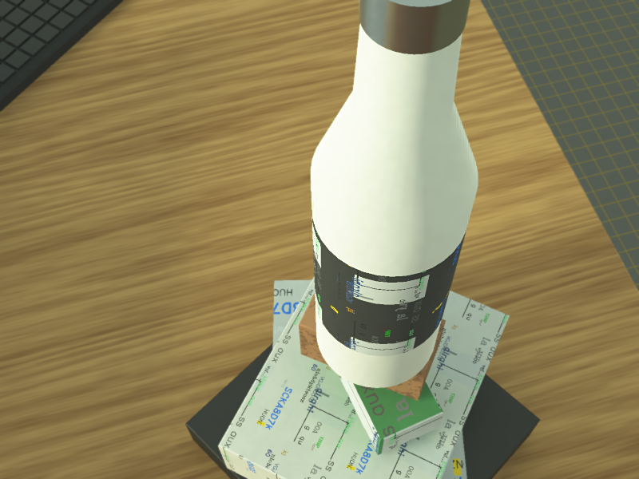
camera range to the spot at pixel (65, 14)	75.2 cm.
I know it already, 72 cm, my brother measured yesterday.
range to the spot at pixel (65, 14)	72 cm.
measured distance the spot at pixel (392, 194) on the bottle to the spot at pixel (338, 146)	2.3 cm.
